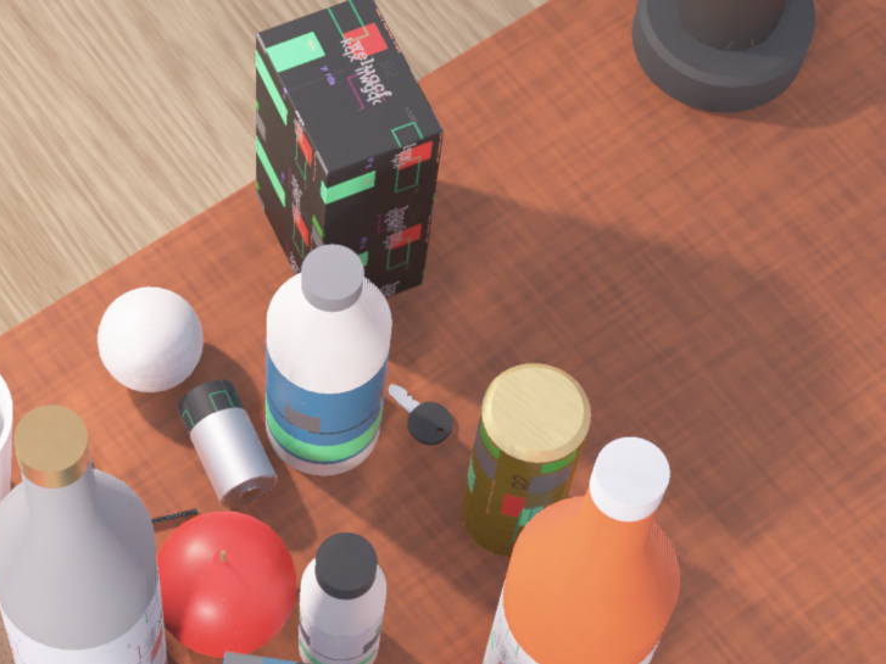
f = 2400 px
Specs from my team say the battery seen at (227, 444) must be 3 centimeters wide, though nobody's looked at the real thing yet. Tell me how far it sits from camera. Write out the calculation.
True size ≈ 3.2 cm
Endpoints: (198, 456), (254, 430)
Size in the image = √((254 - 198)² + (456 - 430)²) = 62 px
Distance = focal length × true size / size in the image = 2400 × 3.2 / 62 = 123.9 cm
